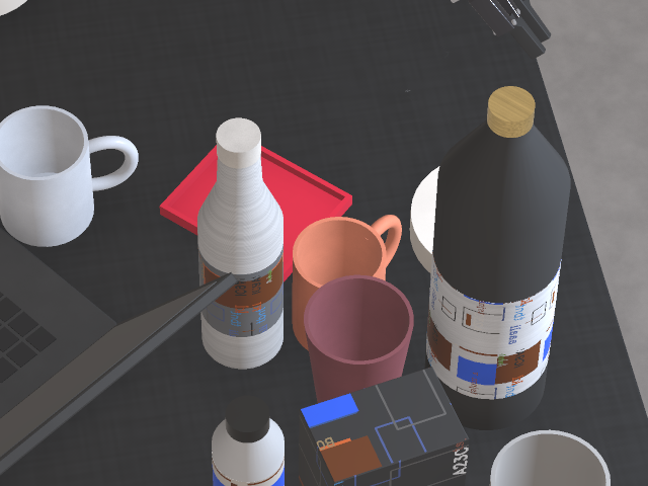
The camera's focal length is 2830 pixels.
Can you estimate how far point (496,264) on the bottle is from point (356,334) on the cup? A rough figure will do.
18 centimetres
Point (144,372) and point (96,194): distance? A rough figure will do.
17 centimetres
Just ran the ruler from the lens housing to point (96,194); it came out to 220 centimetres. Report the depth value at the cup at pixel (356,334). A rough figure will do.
206 centimetres
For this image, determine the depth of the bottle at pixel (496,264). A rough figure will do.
191 centimetres
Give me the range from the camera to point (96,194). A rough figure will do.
220 centimetres
